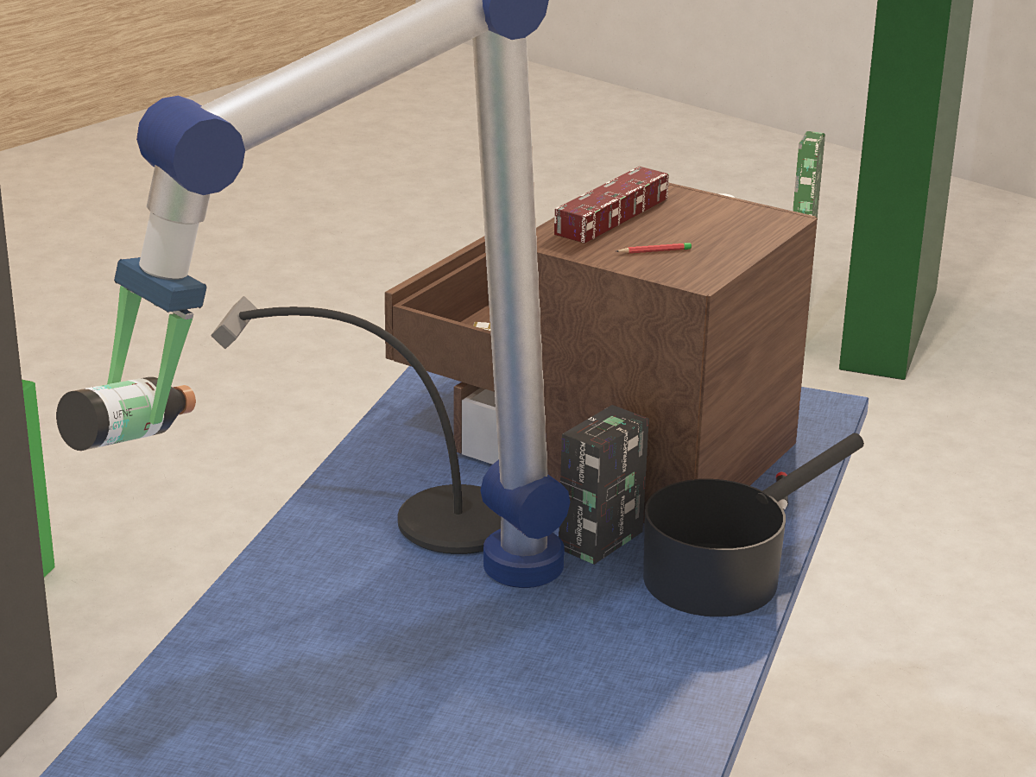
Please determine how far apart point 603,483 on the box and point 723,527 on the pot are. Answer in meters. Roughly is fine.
0.2 meters
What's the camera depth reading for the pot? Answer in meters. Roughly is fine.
2.4 meters
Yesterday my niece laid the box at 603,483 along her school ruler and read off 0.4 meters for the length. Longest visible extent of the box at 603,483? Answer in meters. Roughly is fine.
0.4 meters
